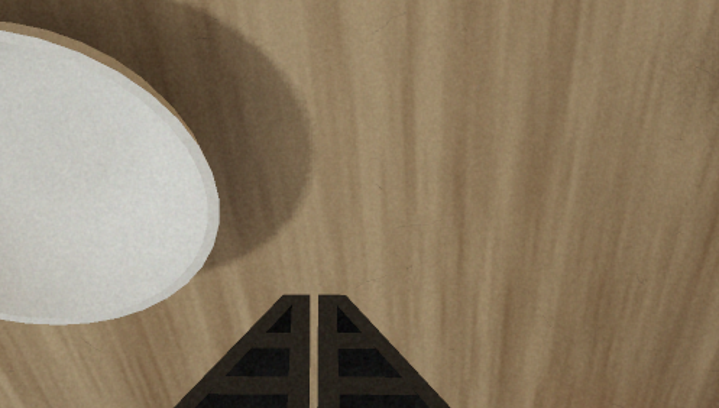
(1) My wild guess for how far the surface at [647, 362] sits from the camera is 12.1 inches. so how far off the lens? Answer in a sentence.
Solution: The range from the camera to the surface at [647, 362] is 12.9 inches.
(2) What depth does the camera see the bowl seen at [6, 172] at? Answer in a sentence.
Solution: The camera sees the bowl seen at [6, 172] at a depth of 9.8 inches.
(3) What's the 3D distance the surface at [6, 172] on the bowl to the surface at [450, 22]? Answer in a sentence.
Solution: The direct distance between the surface at [6, 172] on the bowl and the surface at [450, 22] works out to 5.1 inches.
